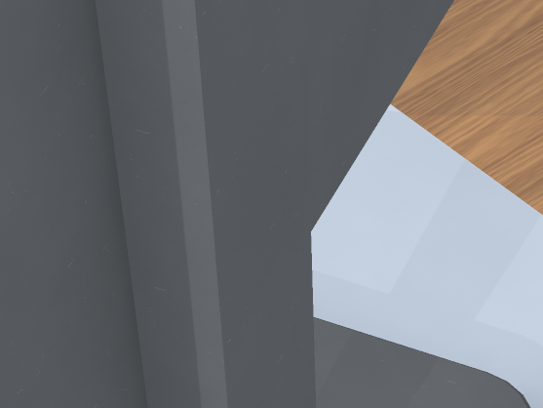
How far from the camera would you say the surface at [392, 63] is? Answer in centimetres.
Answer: roughly 63.4 cm
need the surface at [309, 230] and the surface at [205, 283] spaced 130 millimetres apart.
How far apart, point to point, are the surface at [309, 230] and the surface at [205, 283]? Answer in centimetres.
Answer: roughly 6.2 cm
